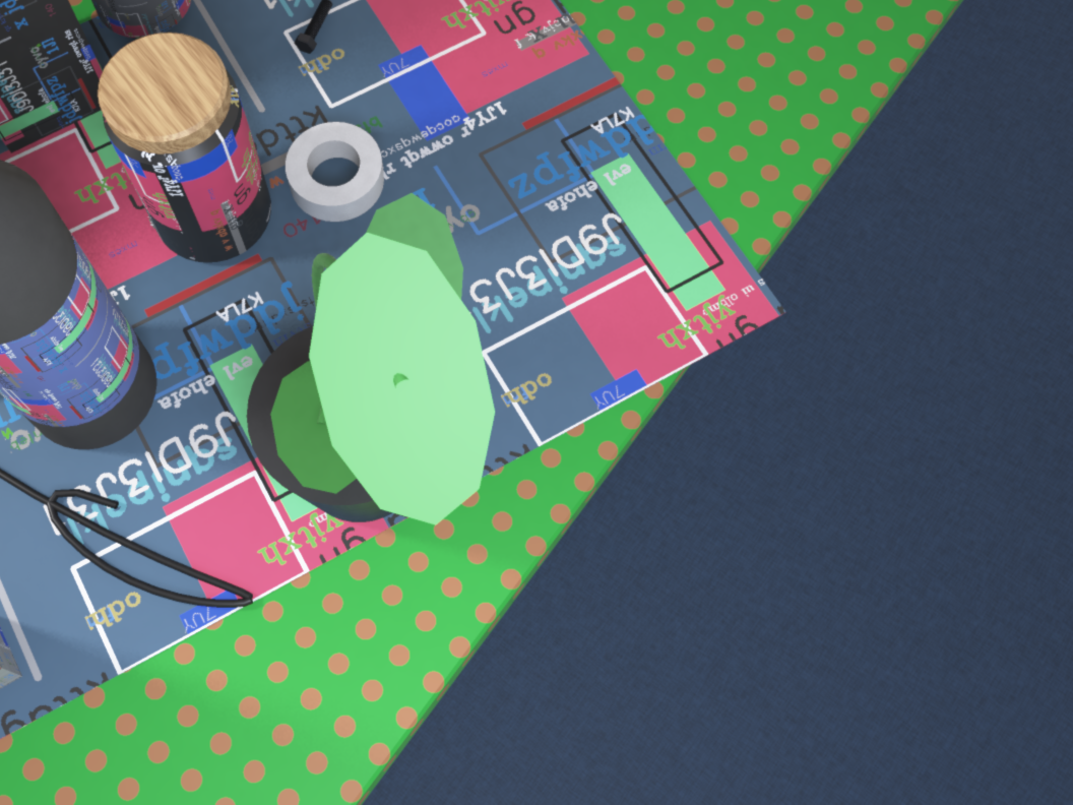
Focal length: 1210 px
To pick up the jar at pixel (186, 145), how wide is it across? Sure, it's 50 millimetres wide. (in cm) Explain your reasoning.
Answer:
Physical size = 5.0 cm, as given
Answer: 5.0 cm
